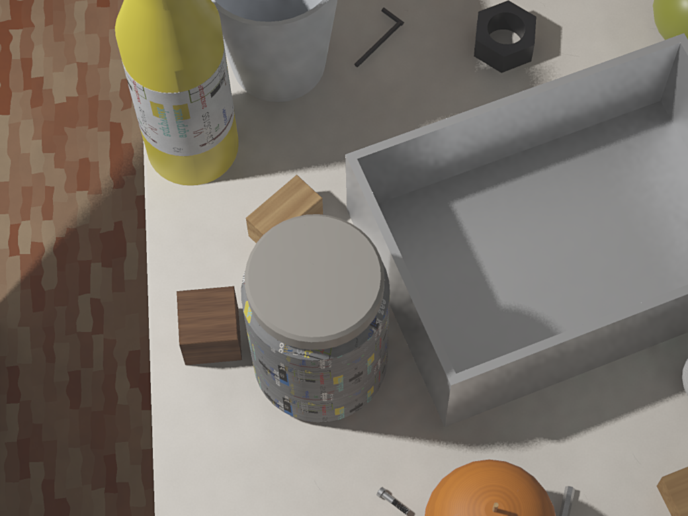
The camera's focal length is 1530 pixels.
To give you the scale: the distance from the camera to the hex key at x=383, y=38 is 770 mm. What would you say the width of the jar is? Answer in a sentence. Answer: Edge to edge, the jar spans 58 mm.
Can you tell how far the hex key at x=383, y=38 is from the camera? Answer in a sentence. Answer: Along the camera's viewing axis, the hex key at x=383, y=38 is 770 mm out.
